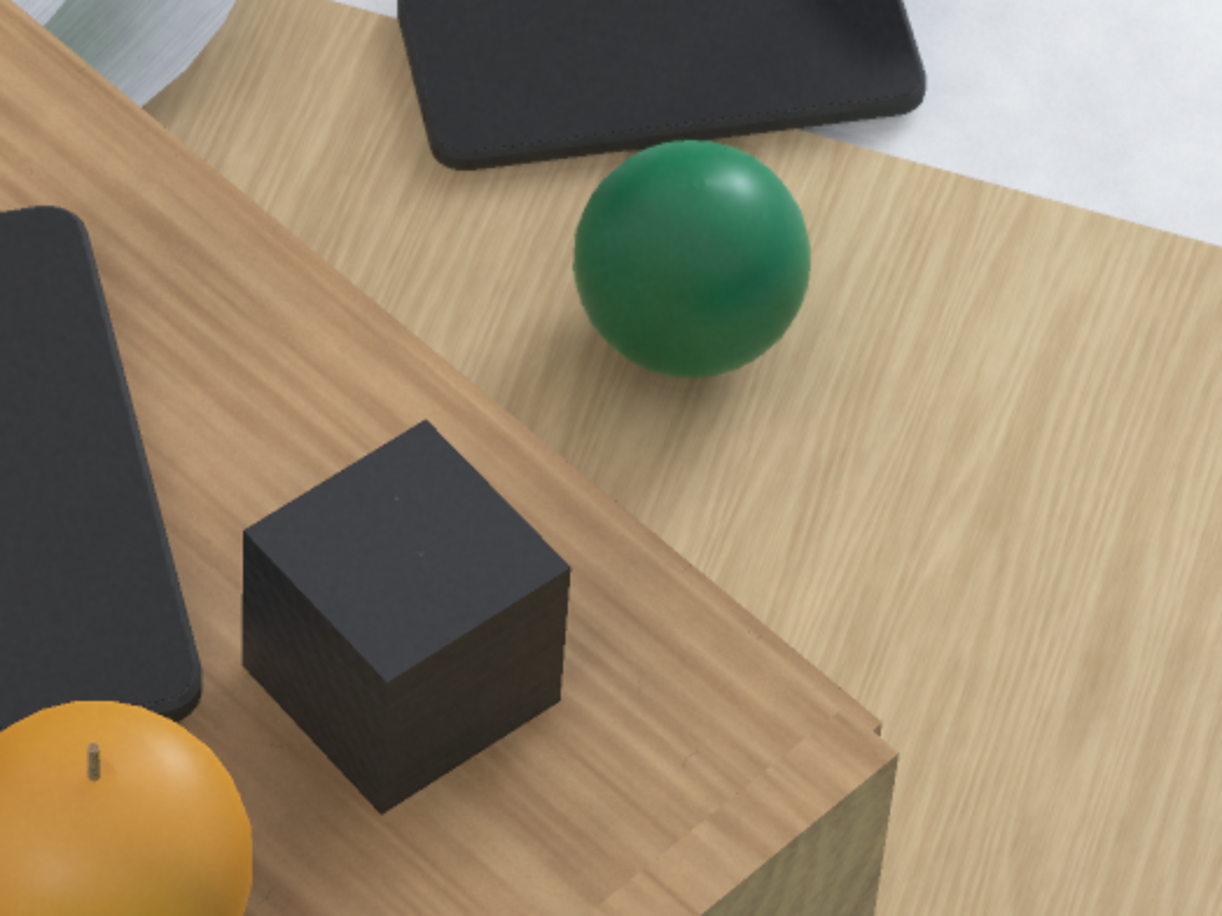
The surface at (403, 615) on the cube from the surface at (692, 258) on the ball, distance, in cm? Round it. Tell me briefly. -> roughly 44cm
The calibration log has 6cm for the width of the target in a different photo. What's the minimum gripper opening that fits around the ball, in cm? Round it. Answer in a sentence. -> I'd estimate 7cm.
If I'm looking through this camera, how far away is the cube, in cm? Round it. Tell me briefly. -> Somewhere near 139cm.
